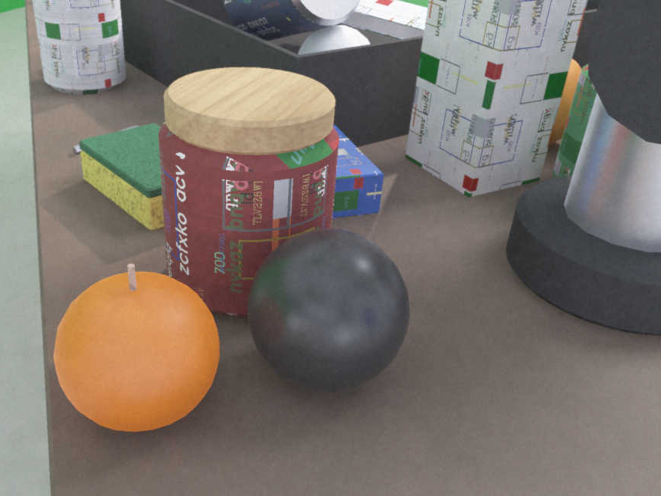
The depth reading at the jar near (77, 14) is 54 centimeters.
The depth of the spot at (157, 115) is 55 centimeters.
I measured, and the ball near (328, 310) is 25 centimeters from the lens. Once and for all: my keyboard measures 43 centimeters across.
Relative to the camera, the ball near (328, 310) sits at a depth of 25 centimeters.
